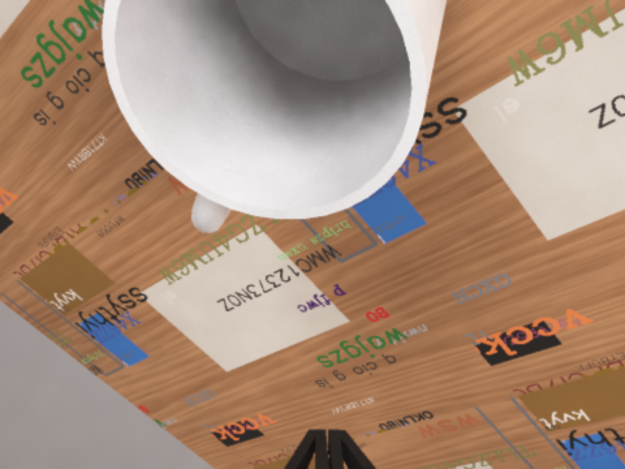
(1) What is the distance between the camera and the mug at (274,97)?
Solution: 20 centimetres
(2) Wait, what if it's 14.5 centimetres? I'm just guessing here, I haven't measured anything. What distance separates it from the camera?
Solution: 20 centimetres
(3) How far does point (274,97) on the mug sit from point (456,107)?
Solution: 6.6 centimetres
